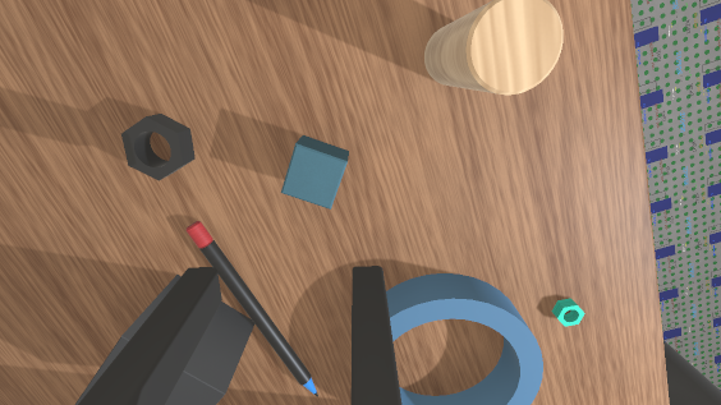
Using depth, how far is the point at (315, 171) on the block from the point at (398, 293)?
~83 mm
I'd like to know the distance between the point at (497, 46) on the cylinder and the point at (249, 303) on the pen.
~171 mm
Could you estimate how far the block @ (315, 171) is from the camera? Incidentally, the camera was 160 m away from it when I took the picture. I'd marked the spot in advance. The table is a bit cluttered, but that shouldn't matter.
160 m can't be right. It looks like about 160 mm.
